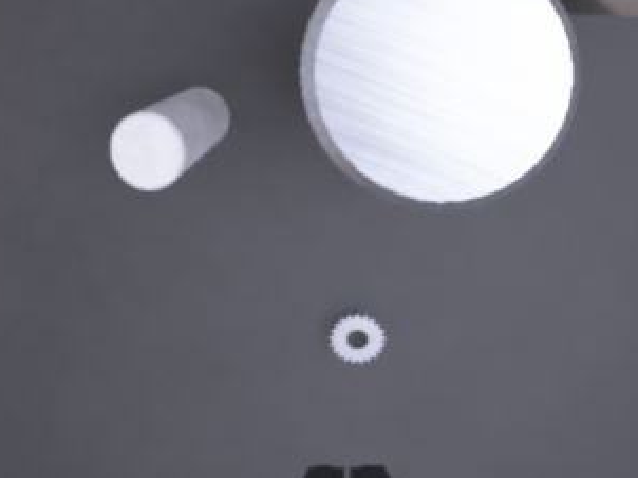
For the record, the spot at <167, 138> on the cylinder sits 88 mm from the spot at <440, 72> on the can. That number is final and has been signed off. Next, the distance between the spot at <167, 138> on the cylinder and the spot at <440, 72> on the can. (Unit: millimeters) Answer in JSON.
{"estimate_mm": 88}

